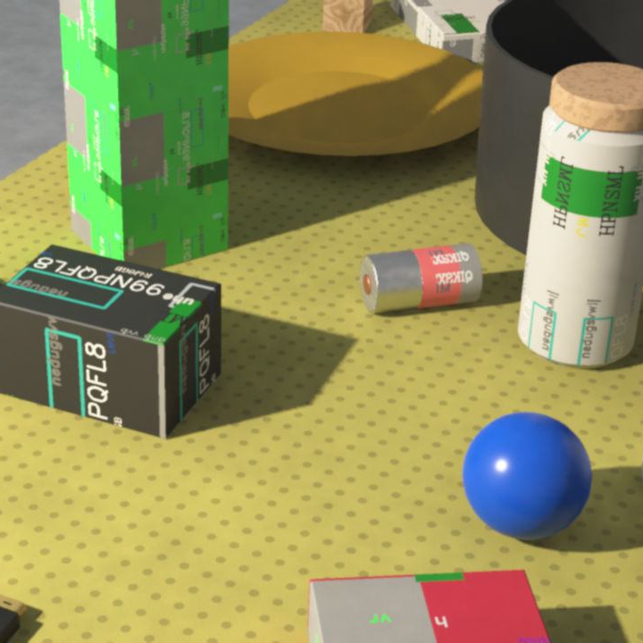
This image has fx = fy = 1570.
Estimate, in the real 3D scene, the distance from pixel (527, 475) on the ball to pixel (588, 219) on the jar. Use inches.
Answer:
about 6.5 inches
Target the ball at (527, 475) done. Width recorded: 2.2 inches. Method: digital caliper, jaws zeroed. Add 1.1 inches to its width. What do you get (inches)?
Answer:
3.3 inches
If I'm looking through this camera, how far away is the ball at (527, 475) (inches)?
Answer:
about 26.7 inches
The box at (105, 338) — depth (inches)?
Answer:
about 30.1 inches
